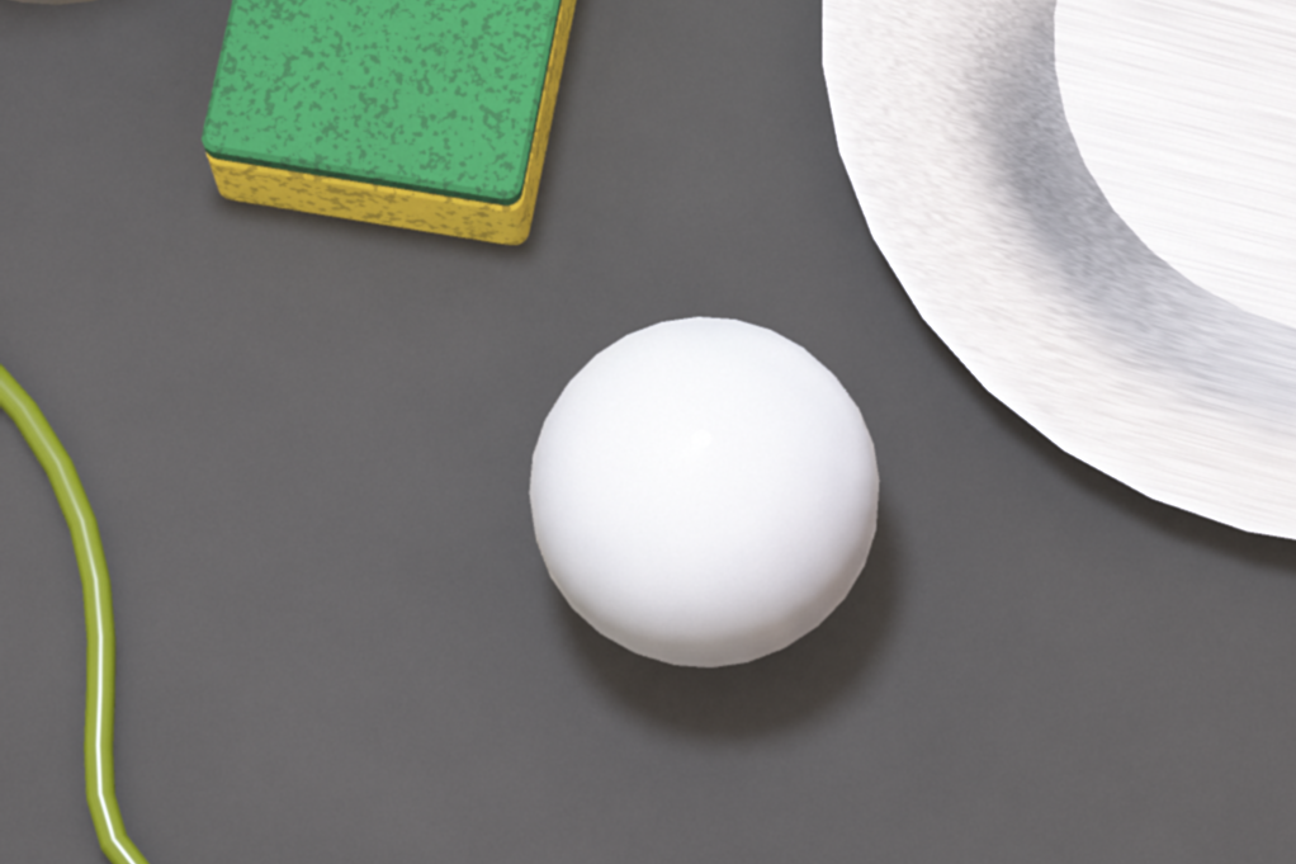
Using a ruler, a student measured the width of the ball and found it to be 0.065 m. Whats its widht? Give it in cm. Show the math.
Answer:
True size = 6.5 cm (given)
Answer: 6.5 cm
